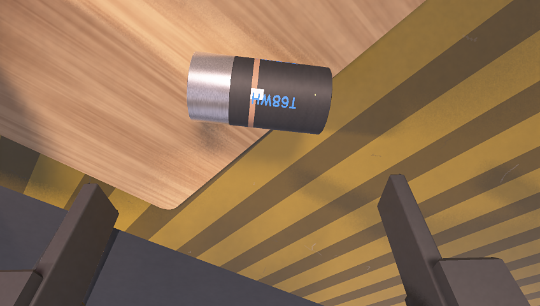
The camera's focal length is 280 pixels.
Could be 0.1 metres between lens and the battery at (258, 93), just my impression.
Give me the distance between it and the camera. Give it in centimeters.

9.7 cm

